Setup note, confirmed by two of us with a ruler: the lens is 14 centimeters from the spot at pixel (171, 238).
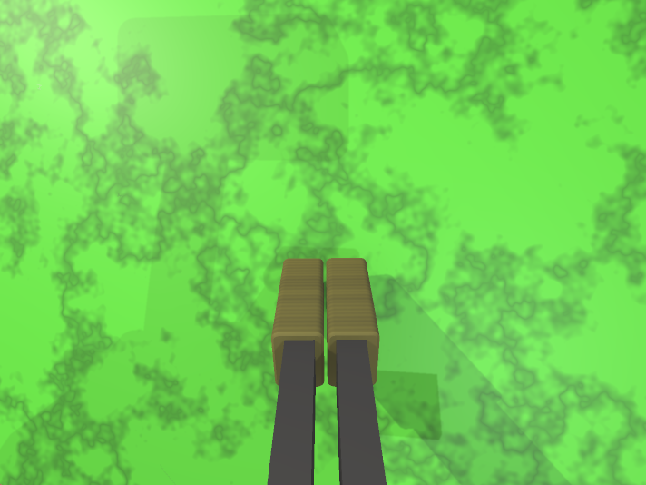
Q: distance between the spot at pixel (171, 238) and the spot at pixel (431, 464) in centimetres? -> I get 11.3 cm.
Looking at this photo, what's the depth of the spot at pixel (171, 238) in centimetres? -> The stated value is 14 cm.
